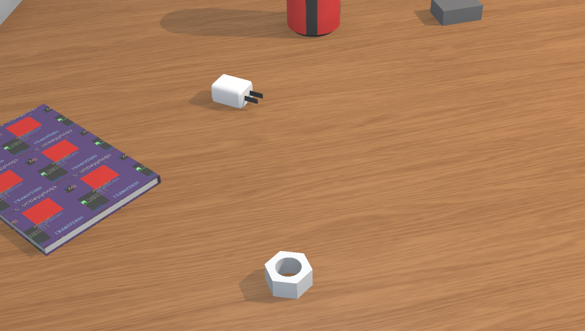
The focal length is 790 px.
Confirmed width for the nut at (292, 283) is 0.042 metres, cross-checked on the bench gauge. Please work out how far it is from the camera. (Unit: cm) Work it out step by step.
Physical size = 4.2 cm, as given
Endpoints: (265, 274), (312, 274)
Apparent size = 312 - 265 = 47 px
Depth = focal length * physical size / apparent size = 790 * 4.2 / 47 = 70.6 cm
